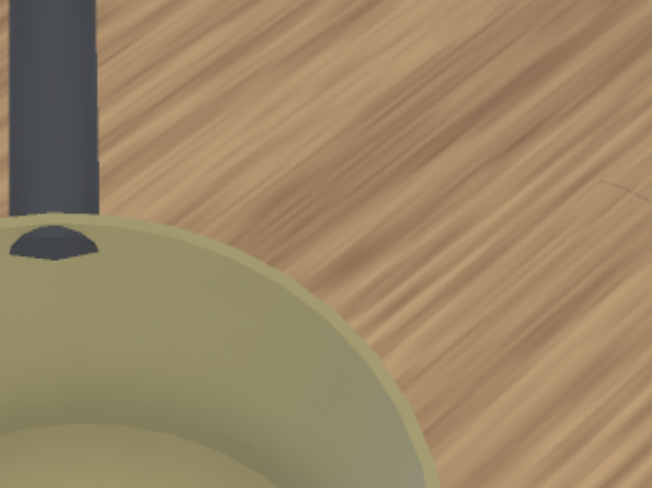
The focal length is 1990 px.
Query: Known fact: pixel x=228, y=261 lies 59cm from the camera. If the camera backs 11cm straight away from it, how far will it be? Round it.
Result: 70cm
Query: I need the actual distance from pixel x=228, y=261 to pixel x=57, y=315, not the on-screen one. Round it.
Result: 7cm
